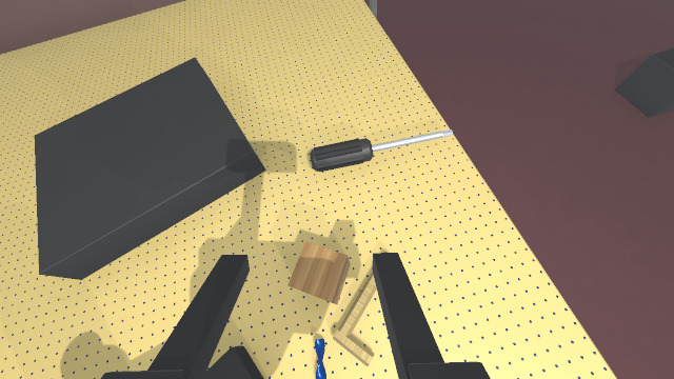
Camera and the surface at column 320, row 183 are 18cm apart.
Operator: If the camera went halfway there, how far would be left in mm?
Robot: 90 mm
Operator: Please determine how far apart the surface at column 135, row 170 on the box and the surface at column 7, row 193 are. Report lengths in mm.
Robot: about 144 mm
